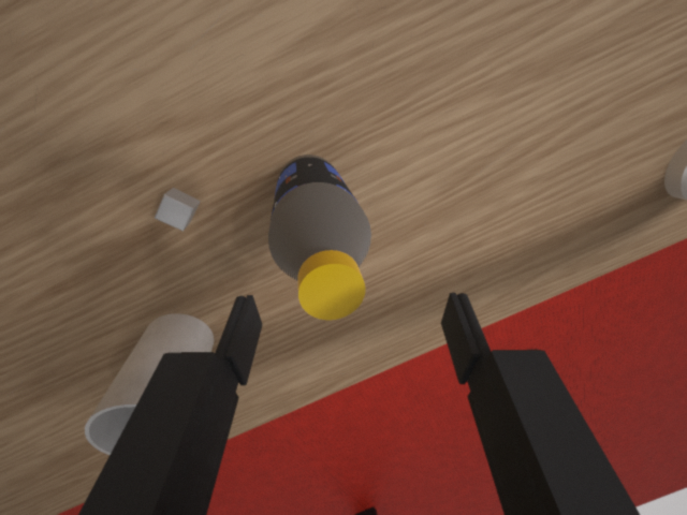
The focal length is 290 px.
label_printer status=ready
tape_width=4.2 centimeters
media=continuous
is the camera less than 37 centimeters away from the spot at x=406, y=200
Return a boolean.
True
